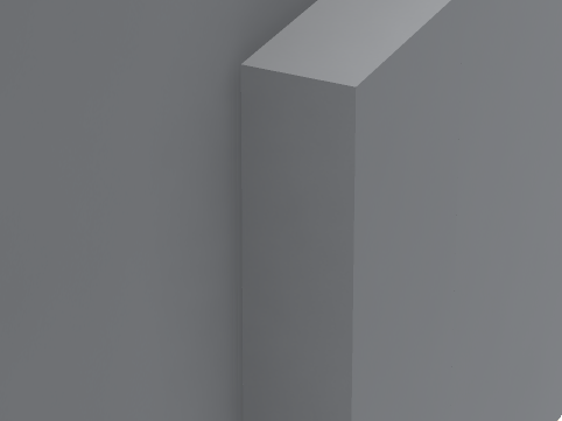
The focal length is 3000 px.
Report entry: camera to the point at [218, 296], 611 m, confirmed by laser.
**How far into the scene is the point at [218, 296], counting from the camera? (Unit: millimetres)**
Roughly 611 millimetres. The 611 m figure must have the wrong number or unit.

